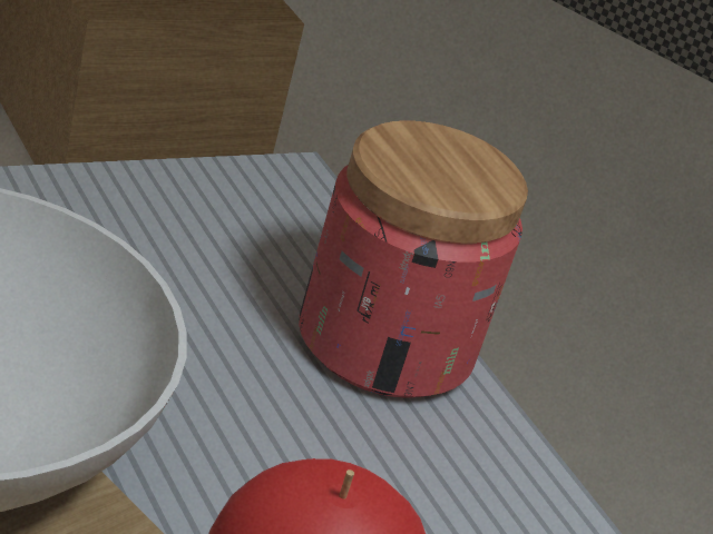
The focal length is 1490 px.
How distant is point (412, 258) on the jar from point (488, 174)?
Roughly 0.054 m.
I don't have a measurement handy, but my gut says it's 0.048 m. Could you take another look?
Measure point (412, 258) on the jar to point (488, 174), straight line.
They're about 0.054 m apart.
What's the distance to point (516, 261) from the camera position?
That's 2.171 m.
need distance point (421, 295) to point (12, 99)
About 1.636 m apart.
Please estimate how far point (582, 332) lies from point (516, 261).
Just about 0.167 m.
